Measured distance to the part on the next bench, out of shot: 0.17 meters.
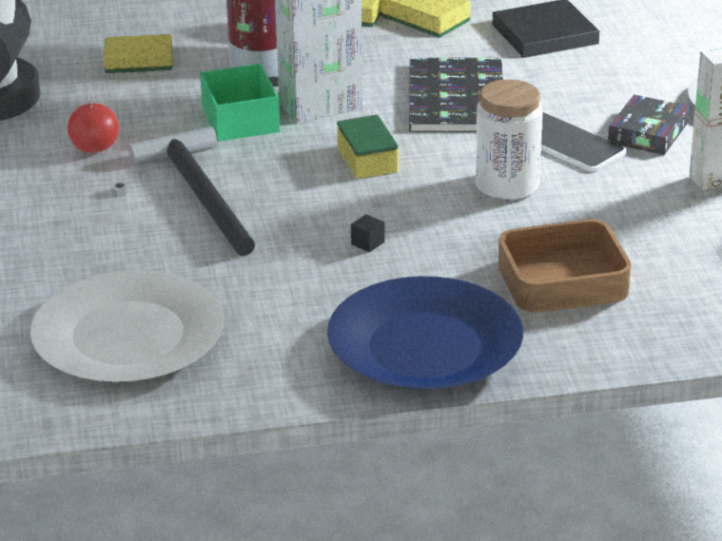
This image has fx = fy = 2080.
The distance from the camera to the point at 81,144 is 2.64 meters.
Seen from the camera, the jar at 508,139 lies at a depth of 2.5 meters.
